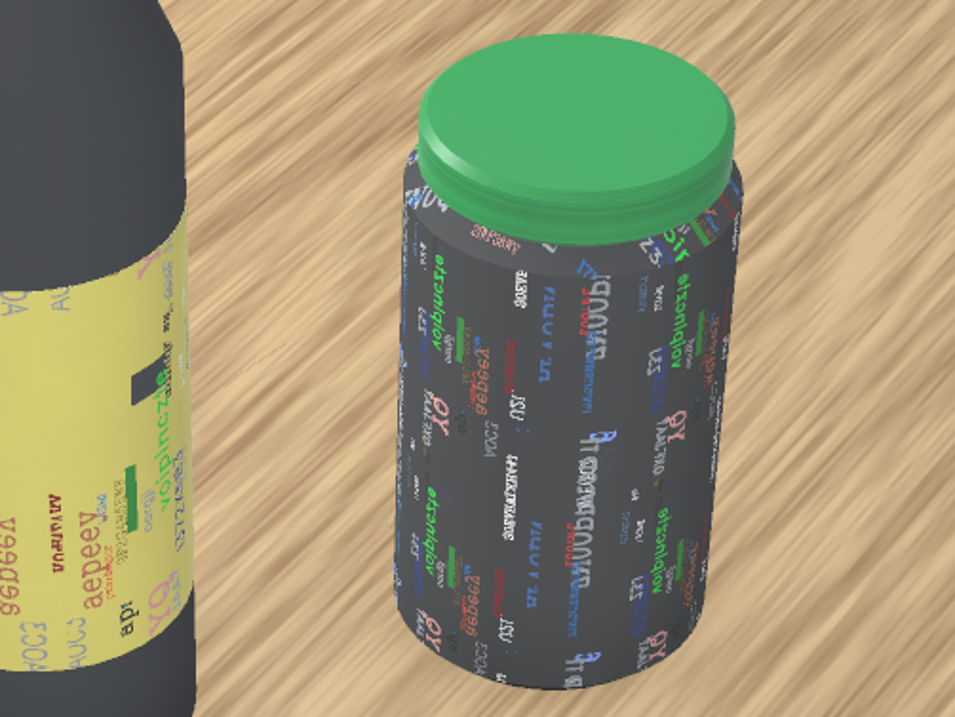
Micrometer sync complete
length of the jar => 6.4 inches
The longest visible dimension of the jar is 6.4 inches.
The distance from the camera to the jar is 34.1 inches.
